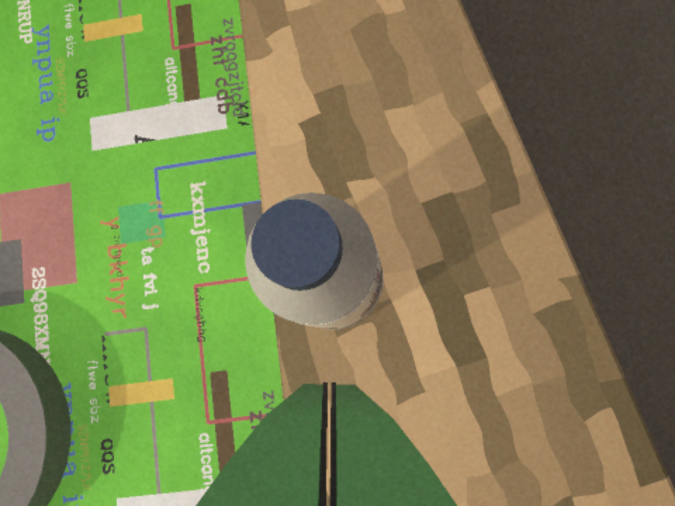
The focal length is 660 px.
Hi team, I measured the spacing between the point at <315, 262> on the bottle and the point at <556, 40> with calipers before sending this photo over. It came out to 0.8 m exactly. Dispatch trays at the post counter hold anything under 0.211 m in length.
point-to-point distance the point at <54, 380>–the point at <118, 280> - 0.076 m
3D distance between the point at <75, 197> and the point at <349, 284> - 0.239 m
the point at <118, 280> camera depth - 0.436 m
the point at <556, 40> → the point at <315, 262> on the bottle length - 0.8 m
